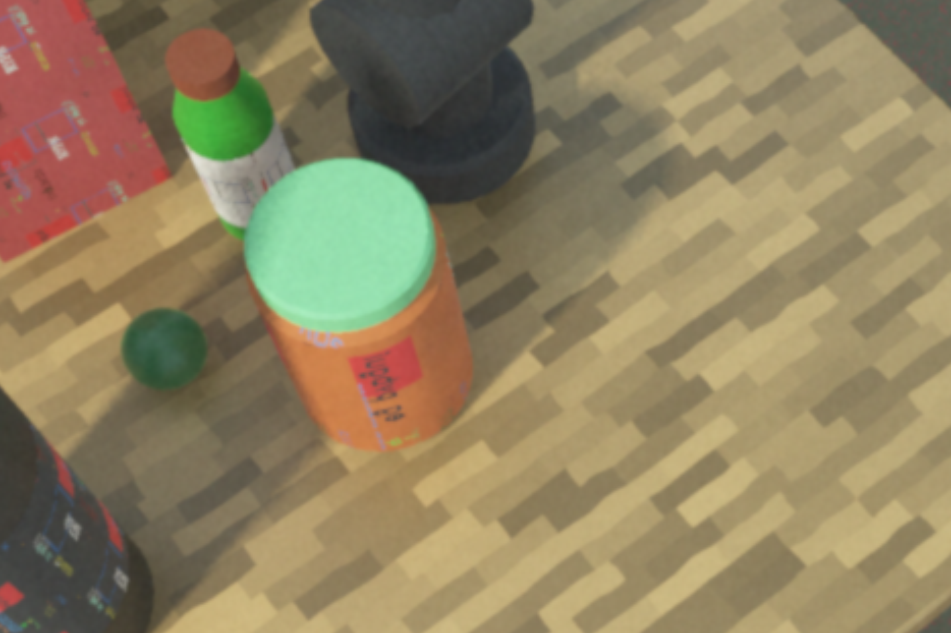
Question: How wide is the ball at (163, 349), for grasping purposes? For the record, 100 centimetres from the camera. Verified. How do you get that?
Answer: Depth ≈ 100.0 cm, as given
Opposite edges: (121, 349), (206, 349)
Span in the image = 206 − 121 = 85 px
Focal length ≈ 1630 px
Physical span = depth × span in the image / focal length = 100.0 × 85 / 1630 = 5.2 cm
